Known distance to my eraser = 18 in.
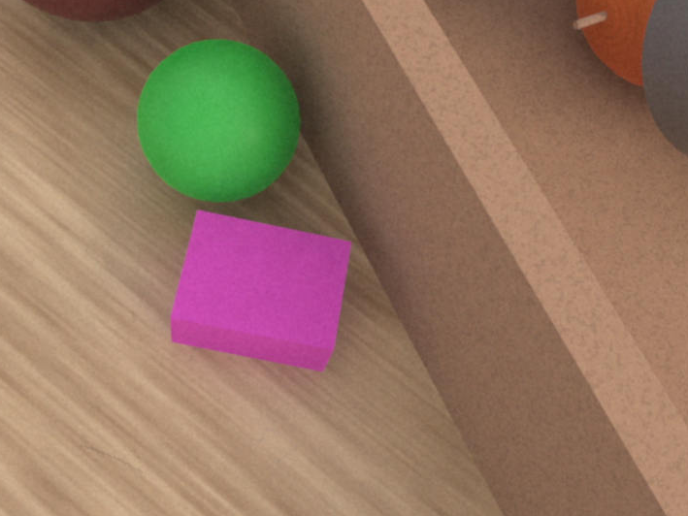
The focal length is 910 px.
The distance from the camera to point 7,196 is 10 in.
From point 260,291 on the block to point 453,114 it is 3 in.
